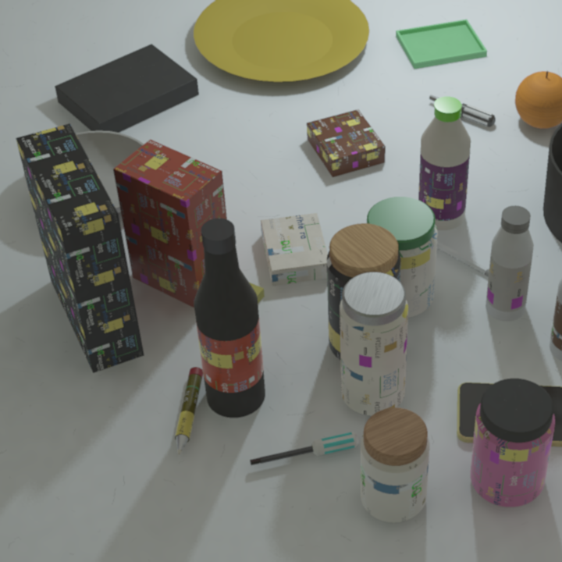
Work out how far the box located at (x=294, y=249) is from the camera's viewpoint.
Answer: 141 cm.
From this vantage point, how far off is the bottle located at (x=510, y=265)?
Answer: Maybe 132 cm.
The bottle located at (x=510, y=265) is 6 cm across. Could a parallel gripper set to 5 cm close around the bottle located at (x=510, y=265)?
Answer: no
